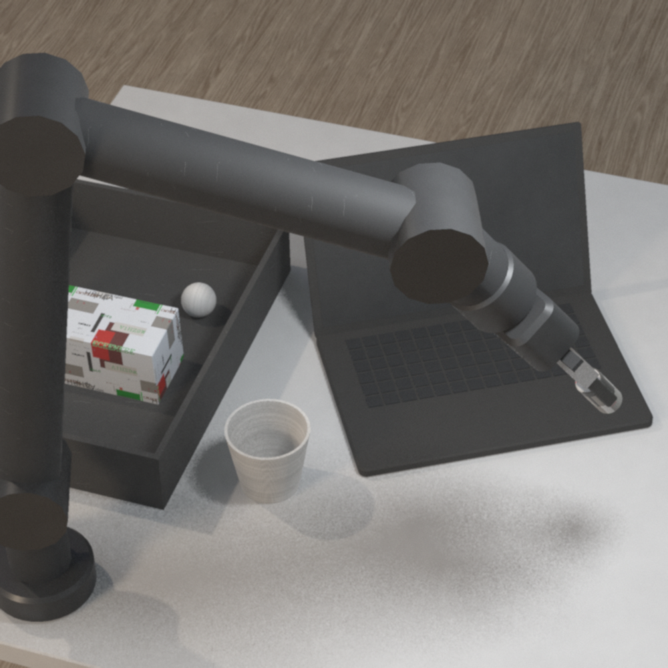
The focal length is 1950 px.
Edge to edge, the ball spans 4 centimetres.
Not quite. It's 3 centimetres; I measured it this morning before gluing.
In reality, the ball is 3 centimetres wide.
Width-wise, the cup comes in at 6 centimetres.
